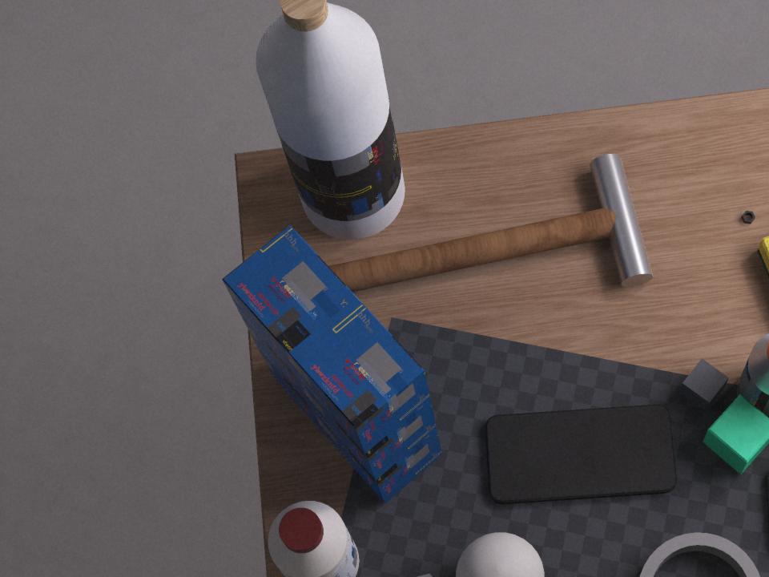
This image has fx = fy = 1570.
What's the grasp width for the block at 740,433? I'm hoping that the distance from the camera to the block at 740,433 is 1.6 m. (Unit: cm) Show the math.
Distance ≈ 120.8 cm
Edge pixels: (720, 416), (760, 451)
Size in the image = √((760 - 720)² + (451 - 416)²) = 53 px
Actual size = distance × size in the image / focal length = 120.8 × 53 / 1570 = 4.1 cm
